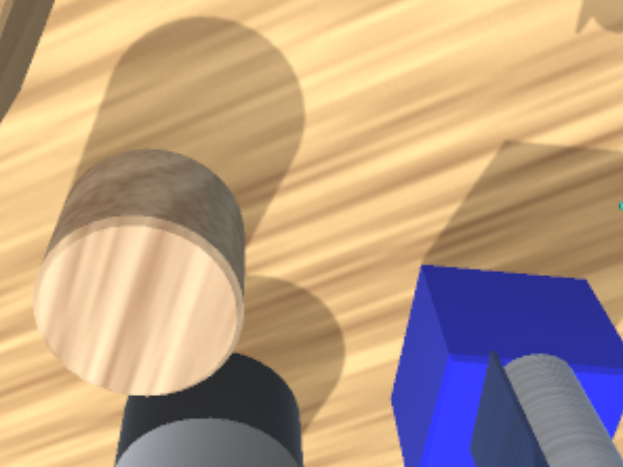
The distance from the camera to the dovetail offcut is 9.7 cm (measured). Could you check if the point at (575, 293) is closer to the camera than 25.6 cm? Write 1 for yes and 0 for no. 1
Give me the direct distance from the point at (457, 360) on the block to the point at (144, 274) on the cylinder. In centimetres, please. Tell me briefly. About 5.8 cm, straight-line.
